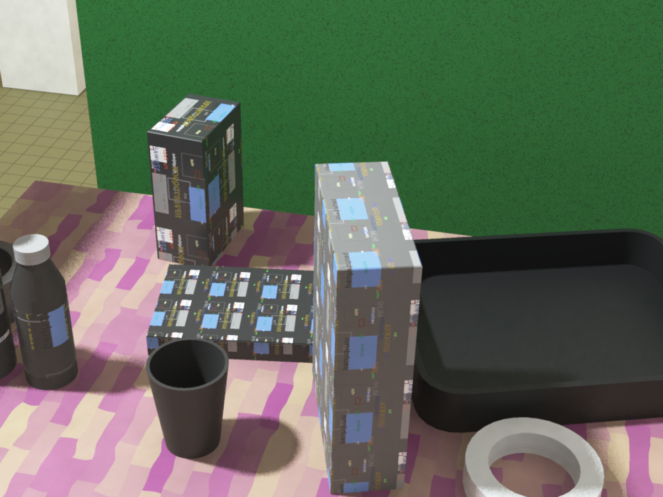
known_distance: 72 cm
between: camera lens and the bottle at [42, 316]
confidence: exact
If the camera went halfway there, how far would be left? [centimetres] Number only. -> 36
